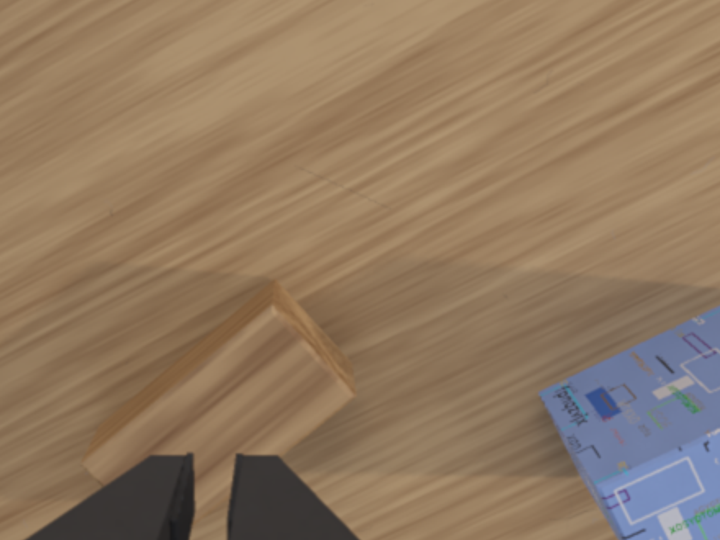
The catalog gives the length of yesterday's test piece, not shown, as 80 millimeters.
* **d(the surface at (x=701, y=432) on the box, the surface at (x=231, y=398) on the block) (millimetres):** 116
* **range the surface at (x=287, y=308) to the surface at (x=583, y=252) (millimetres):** 86
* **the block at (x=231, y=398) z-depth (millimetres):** 241
